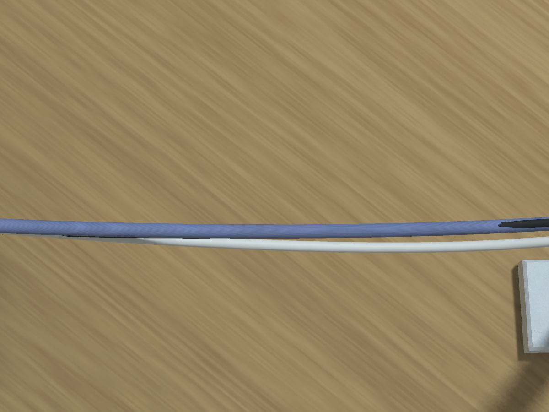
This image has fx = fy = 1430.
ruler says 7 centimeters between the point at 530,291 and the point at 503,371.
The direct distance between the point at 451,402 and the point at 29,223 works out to 49 centimeters.
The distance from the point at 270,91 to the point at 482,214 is 21 centimeters.
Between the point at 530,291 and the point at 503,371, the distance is 7 centimeters.
